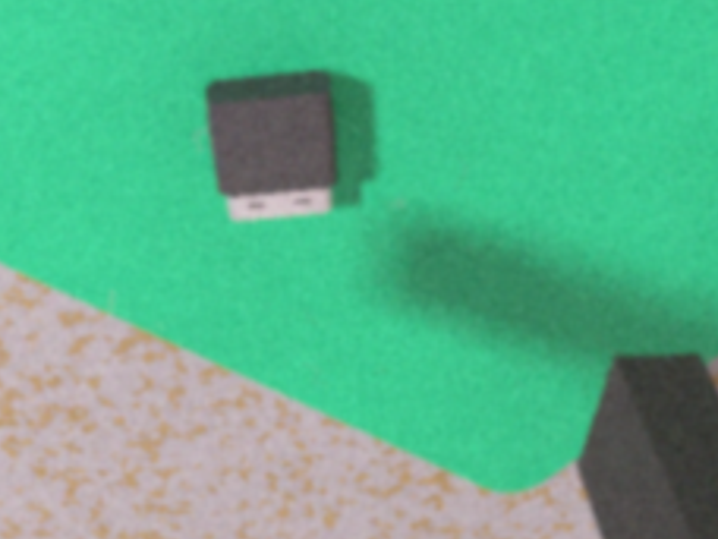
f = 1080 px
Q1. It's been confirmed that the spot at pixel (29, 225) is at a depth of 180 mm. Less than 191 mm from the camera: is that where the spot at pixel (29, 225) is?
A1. Yes.

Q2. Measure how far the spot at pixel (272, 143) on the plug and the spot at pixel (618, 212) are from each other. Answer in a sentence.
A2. The spot at pixel (272, 143) on the plug and the spot at pixel (618, 212) are 63 mm apart.

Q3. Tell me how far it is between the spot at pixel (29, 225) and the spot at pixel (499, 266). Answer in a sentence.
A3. The Euclidean distance from the spot at pixel (29, 225) to the spot at pixel (499, 266) measures 83 mm.

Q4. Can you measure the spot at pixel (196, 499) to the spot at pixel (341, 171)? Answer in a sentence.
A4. A straight line from the spot at pixel (196, 499) to the spot at pixel (341, 171) would be 95 mm long.

